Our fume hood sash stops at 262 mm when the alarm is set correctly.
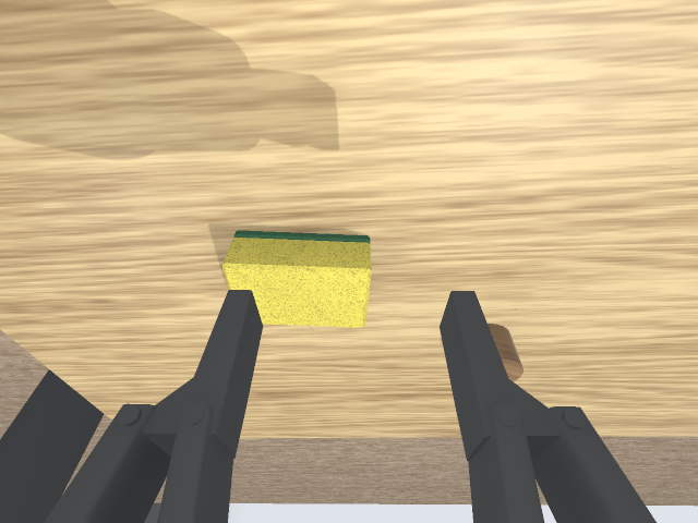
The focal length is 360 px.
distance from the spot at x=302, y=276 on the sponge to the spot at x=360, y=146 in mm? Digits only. 79
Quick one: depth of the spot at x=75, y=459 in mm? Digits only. 1894
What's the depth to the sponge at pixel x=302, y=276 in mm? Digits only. 205
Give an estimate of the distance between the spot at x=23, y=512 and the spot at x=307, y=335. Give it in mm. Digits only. 2213
